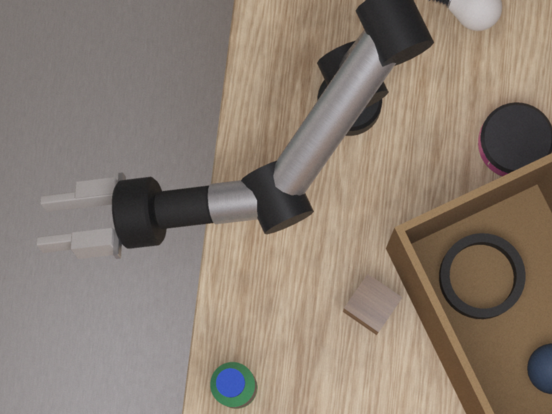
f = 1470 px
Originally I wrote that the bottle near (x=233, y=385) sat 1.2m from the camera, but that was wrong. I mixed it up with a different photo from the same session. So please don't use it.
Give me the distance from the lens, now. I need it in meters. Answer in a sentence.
It's 1.5m away.
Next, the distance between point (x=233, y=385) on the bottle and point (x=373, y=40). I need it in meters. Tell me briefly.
Straight line: 0.4m.
